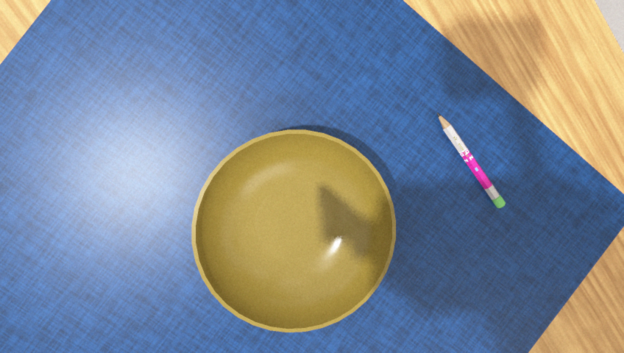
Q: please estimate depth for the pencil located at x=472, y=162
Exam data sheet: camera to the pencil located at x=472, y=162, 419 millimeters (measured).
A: 419 millimeters.
